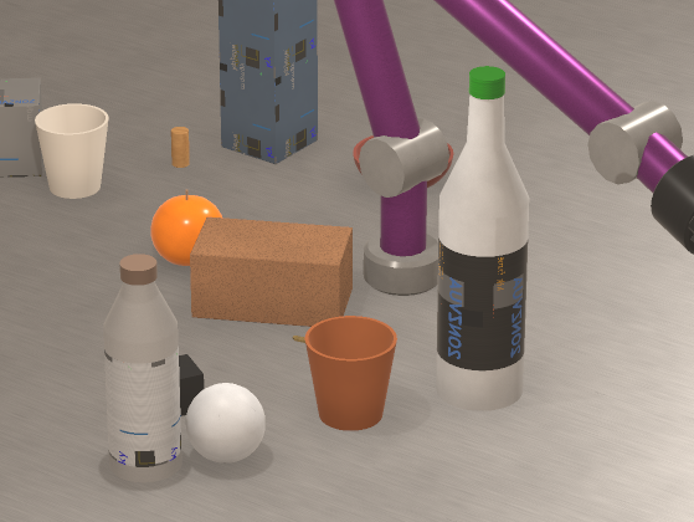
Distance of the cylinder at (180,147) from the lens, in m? 2.91
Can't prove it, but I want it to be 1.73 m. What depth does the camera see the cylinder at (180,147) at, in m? 2.91
